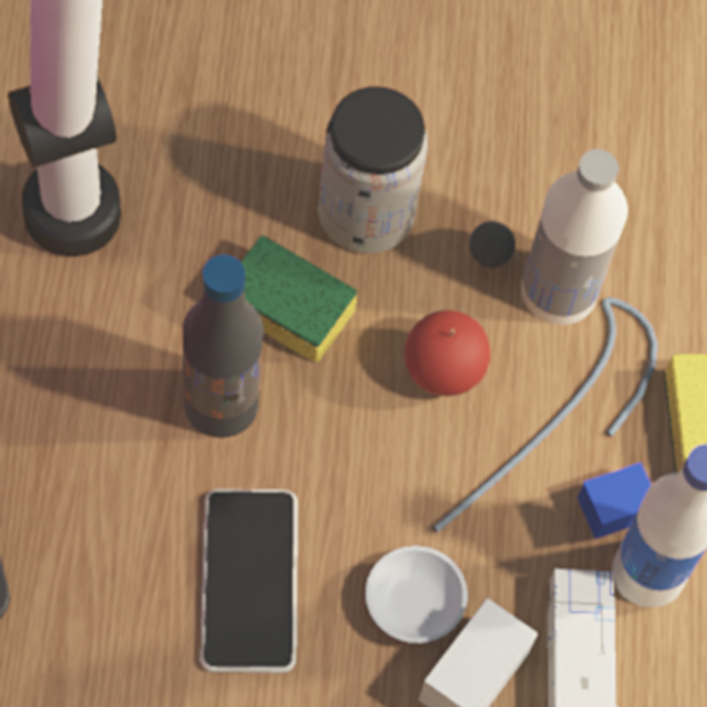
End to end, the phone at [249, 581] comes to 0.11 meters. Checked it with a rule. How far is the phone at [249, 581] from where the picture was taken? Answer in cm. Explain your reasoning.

Physical size ≈ 11.0 cm (your figure)
Edge pixels: (249, 490), (249, 671)
Size in the image = 671 − 490 = 181 px
Focal length ≈ 2230 px
Depth = focal length × physical size / size in the image = 2230 × 11.0 / 181 = 135.5 cm
